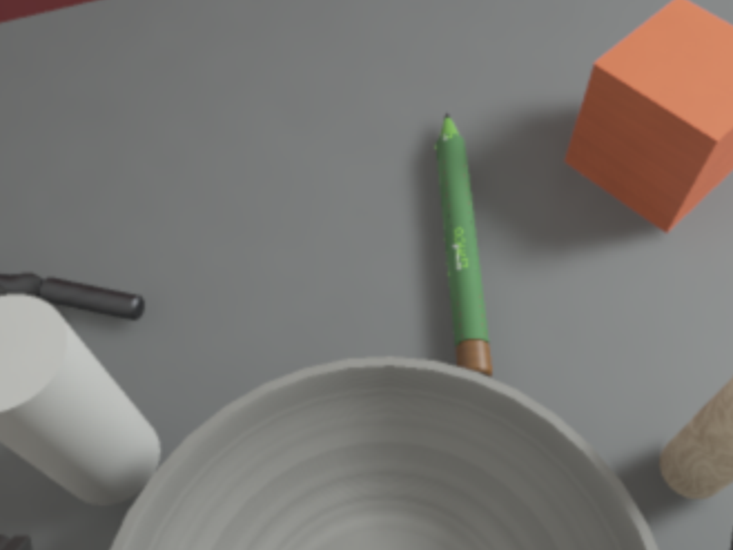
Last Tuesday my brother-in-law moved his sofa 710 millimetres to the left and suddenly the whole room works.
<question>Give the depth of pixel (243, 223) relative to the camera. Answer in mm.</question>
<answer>about 304 millimetres</answer>
